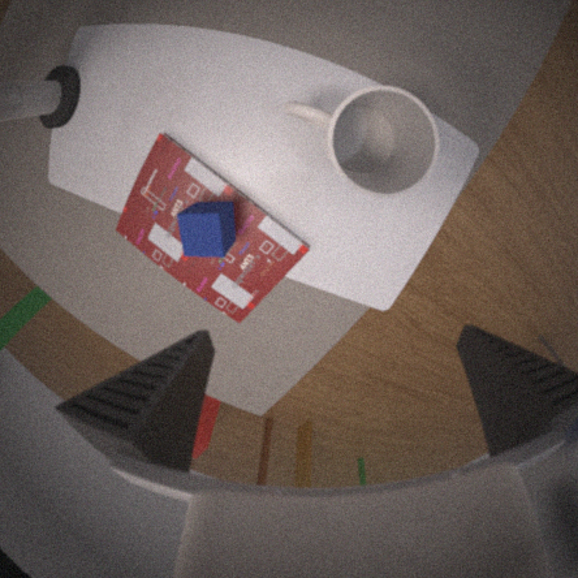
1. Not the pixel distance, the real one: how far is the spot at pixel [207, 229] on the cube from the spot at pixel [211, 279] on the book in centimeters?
About 9.4 centimetres apart.
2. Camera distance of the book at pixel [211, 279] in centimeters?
Its depth is about 31 centimetres.
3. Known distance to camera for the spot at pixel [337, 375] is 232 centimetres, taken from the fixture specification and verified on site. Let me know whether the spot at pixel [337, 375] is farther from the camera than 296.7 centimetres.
nope
